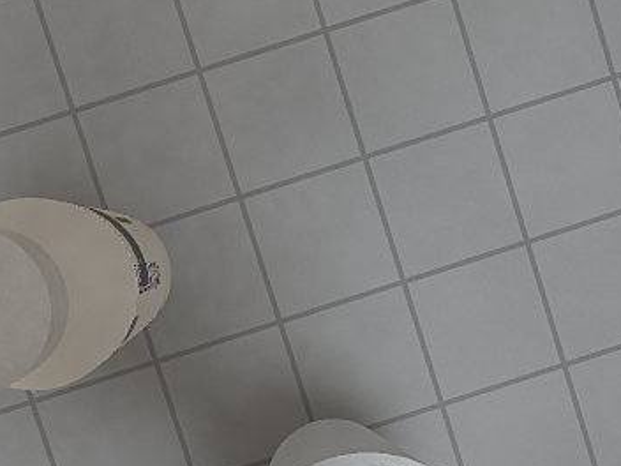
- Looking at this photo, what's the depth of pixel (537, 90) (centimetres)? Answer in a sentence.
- I'd say 27.7 centimeters.
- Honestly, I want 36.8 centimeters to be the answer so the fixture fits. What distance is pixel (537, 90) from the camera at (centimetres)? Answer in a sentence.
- It's about 27.7 centimeters away.
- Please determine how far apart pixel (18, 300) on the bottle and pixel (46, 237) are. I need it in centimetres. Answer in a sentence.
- It comes to 2.5 centimeters.
